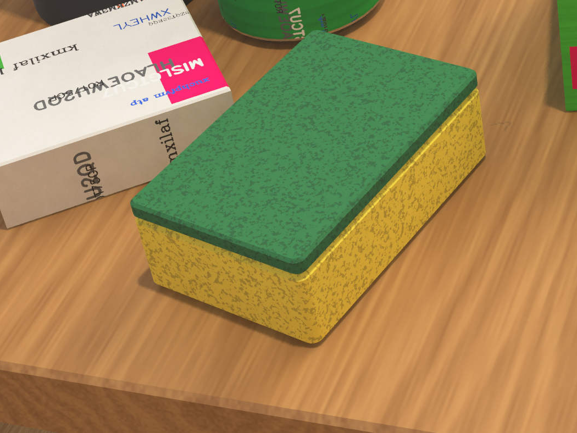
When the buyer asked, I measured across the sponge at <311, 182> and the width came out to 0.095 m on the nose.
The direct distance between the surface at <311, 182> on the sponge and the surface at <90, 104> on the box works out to 0.136 m.
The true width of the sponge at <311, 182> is 0.095 m.
